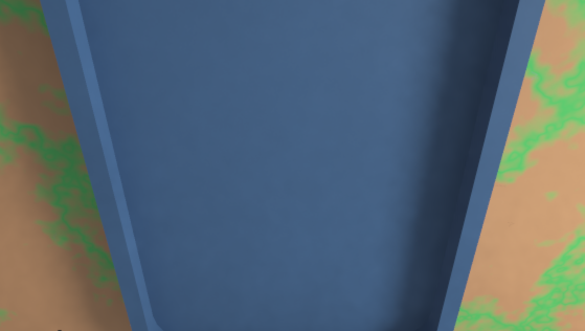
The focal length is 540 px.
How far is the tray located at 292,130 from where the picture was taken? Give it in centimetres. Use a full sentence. The z-distance from the camera to the tray located at 292,130 is 17.5 centimetres.
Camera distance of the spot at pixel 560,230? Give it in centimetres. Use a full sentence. The range from the camera to the spot at pixel 560,230 is 20.8 centimetres.
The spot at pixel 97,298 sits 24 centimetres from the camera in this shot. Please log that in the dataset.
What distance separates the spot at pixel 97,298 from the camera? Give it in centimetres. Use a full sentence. Seen from the camera, the spot at pixel 97,298 lies at a depth of 24 centimetres.
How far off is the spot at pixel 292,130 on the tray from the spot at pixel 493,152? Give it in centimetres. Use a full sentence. Taking depth into account, the spot at pixel 292,130 on the tray and the spot at pixel 493,152 are 6.8 centimetres apart.
